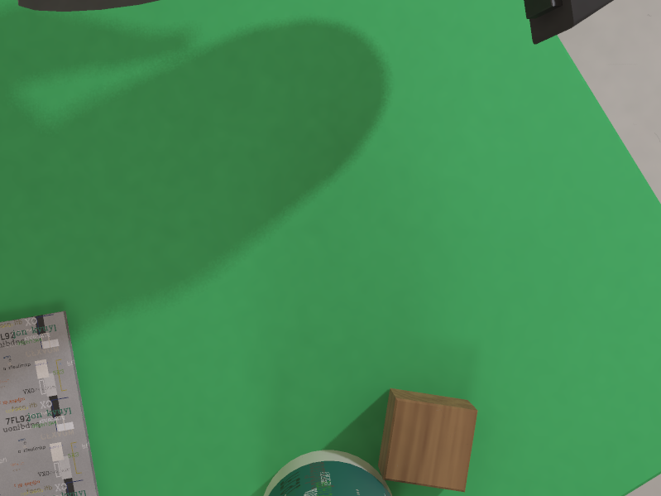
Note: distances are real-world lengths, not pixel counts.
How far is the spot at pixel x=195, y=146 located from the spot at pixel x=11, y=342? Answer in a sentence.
It comes to 171 mm.
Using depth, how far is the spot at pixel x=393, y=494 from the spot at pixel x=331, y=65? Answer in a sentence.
It's about 279 mm.
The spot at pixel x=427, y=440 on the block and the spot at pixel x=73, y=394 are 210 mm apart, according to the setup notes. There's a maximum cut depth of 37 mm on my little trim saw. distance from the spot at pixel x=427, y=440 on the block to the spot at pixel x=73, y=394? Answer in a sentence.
You said it's 210 mm.
